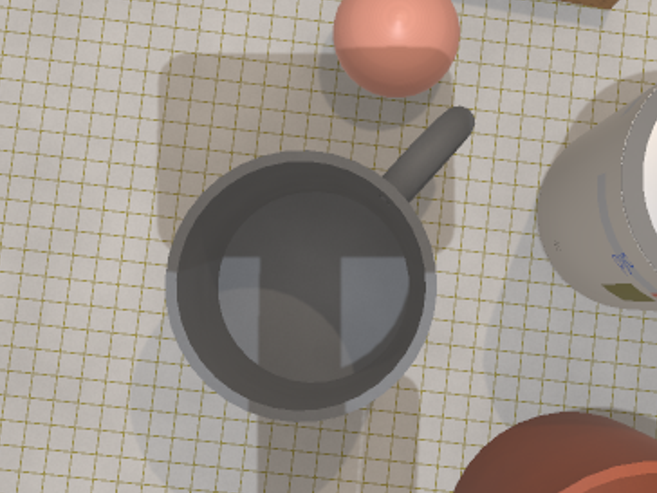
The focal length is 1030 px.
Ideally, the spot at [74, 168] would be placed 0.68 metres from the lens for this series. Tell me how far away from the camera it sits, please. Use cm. 36.6 centimeters.
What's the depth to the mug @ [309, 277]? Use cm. 35.8 centimeters.
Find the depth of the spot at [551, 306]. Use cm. 36 centimeters.
